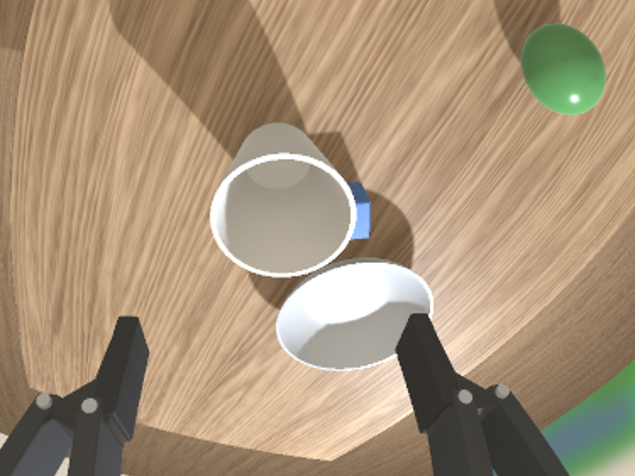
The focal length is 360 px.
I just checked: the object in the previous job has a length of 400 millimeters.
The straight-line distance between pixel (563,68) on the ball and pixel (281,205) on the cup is 222 millimeters.
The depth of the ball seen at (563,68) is 181 millimeters.
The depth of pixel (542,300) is 402 millimeters.
